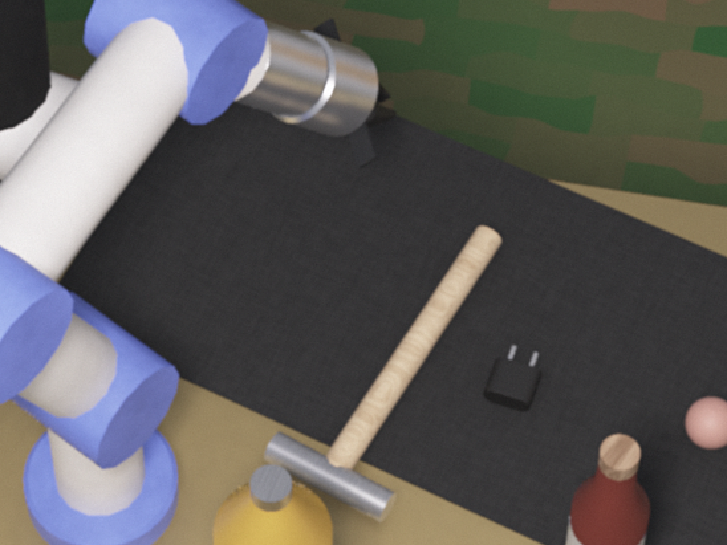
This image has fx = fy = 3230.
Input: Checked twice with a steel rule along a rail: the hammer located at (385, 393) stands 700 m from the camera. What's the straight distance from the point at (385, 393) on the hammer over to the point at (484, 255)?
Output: 0.16 m
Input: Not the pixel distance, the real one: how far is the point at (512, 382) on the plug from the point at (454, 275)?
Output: 0.11 m
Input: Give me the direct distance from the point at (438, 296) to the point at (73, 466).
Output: 0.37 m
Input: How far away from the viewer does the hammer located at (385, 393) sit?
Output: About 2.68 m, going by the photo. Is 700 m a typo?
